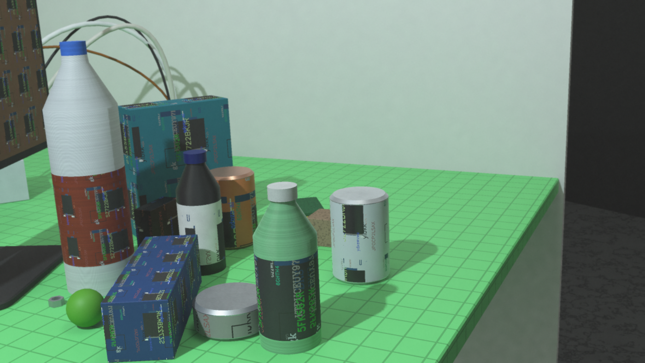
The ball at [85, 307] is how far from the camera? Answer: 30.5 in
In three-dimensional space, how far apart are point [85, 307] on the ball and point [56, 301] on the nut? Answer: 3.8 in
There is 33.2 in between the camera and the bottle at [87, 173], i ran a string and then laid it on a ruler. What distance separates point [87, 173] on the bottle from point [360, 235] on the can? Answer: 13.2 in
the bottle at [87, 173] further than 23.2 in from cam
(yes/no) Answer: yes
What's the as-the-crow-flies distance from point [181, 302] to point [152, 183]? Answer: 13.5 in
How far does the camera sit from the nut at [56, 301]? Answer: 33.5 in
